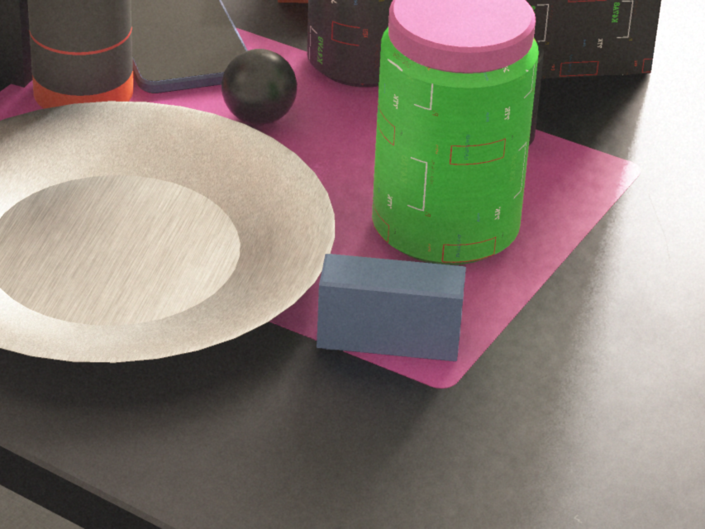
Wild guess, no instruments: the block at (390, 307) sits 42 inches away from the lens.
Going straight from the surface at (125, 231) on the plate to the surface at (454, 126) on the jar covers 7 inches.
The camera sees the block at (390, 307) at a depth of 40 inches.
